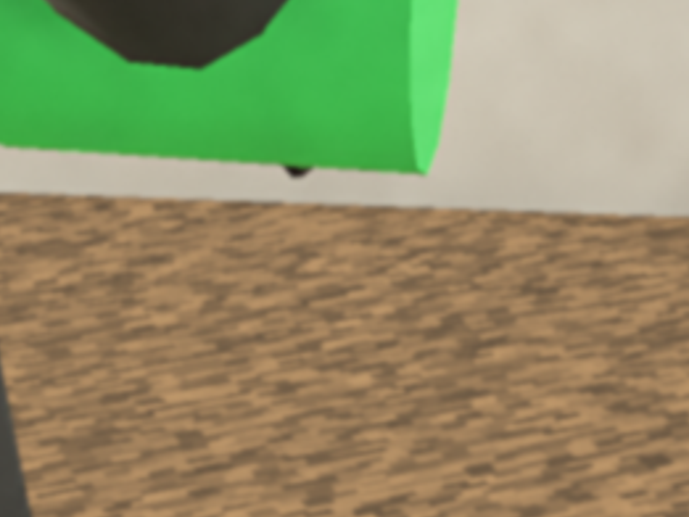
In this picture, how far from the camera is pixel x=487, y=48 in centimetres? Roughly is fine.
352 cm
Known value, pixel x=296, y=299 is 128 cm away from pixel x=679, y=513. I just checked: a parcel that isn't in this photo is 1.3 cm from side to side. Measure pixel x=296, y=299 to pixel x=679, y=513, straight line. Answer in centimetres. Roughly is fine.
128 cm
